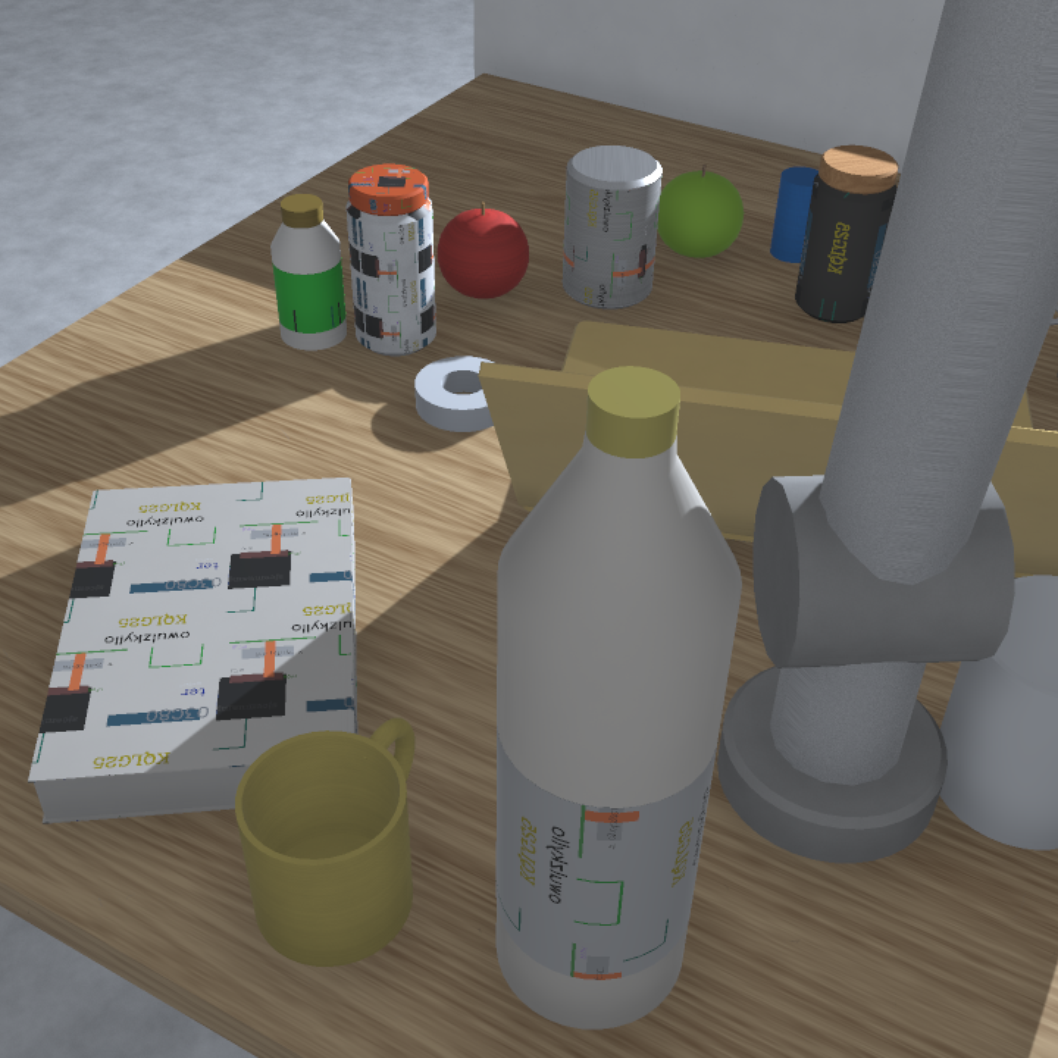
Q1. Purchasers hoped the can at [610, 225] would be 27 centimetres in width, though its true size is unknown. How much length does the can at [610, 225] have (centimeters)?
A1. 12.5

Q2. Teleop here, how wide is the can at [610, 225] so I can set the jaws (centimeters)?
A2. 7.1

